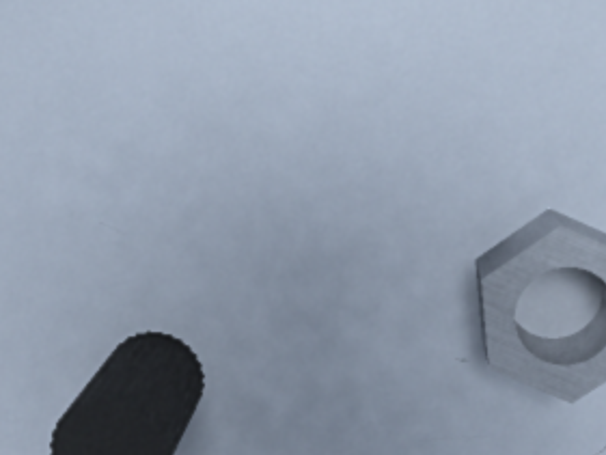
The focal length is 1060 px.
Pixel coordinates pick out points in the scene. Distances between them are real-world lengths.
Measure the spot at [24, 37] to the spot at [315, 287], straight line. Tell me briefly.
Close to 2.5 inches.

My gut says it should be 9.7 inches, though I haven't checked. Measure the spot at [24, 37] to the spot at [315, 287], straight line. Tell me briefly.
Just about 2.5 inches.

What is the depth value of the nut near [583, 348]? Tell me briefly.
It's roughly 6.8 inches from the lens.

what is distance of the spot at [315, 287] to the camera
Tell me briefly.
Depth: 7.2 inches.

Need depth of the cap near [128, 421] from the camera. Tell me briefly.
Approximately 6.1 inches.

